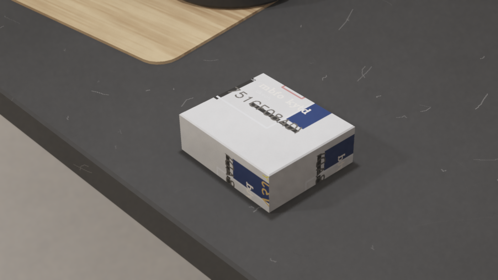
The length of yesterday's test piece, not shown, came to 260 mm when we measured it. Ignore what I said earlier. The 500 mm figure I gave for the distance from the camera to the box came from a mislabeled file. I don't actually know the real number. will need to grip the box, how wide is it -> 88 mm
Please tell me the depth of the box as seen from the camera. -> 502 mm
